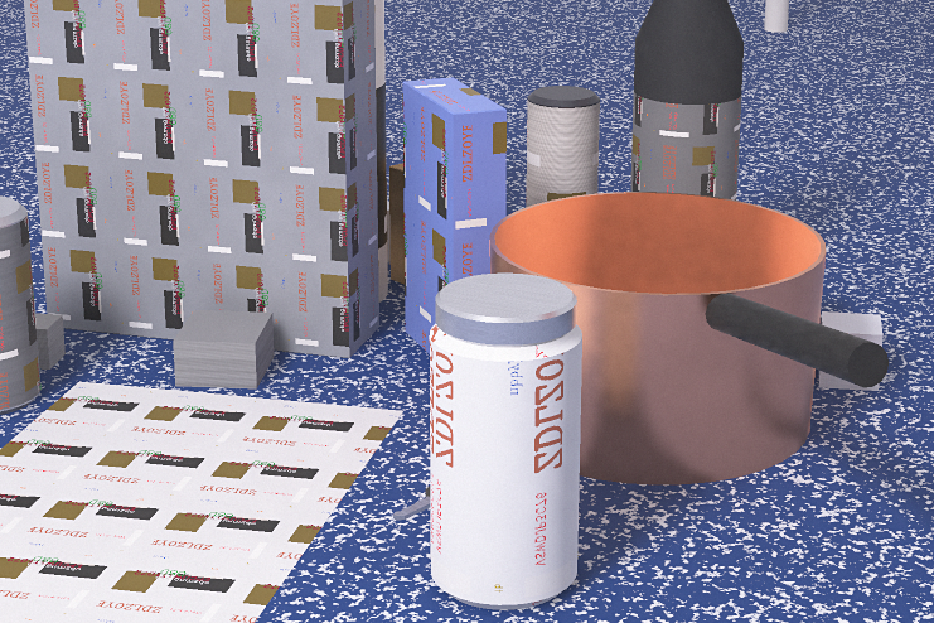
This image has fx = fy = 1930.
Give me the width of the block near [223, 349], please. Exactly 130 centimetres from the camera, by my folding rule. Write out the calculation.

Depth: about 130.0 cm, as given
Endpoints: (174, 349), (272, 349)
Size in the image = 272 - 174 = 98 px
Real size = depth * size in the image / focal length = 130.0 * 98 / 1930 = 6.6 cm
